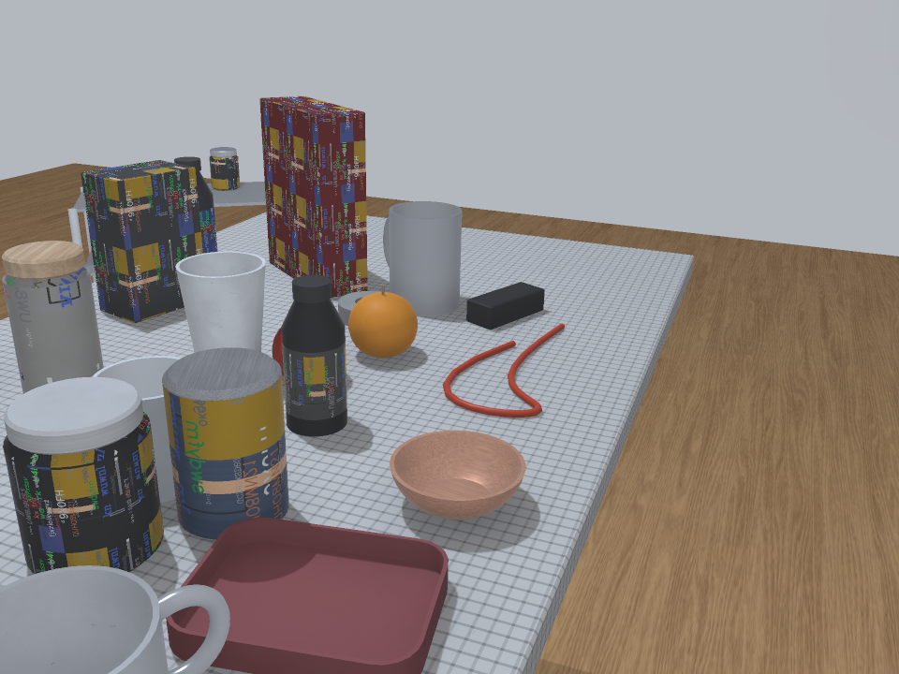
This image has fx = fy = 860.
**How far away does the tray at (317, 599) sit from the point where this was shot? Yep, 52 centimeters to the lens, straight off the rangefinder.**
52 centimeters

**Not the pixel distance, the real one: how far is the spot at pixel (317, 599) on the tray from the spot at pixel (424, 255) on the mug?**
49.8 centimeters

